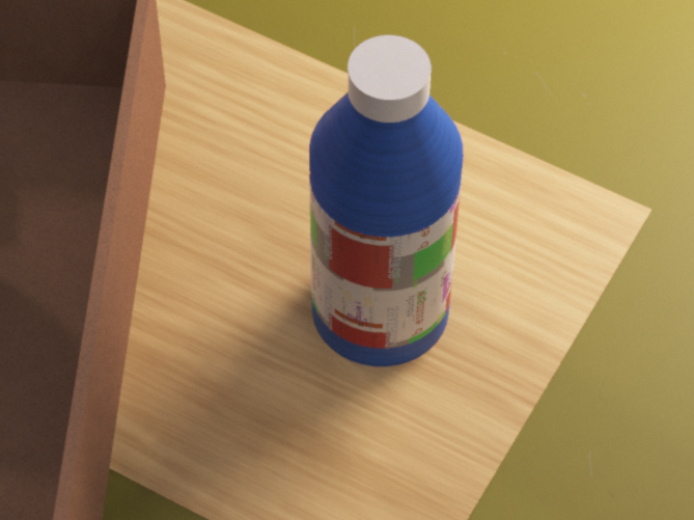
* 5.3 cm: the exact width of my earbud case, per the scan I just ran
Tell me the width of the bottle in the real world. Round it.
6 cm
